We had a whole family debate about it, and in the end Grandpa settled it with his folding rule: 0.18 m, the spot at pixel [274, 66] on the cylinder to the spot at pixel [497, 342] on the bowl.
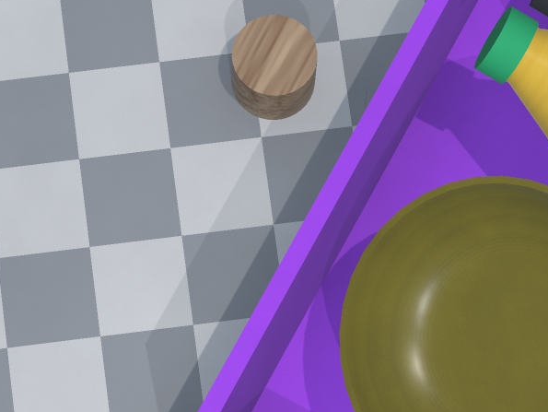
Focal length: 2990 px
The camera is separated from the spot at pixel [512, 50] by 1.26 m.
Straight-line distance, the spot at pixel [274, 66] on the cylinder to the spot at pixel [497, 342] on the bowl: 0.18 m.
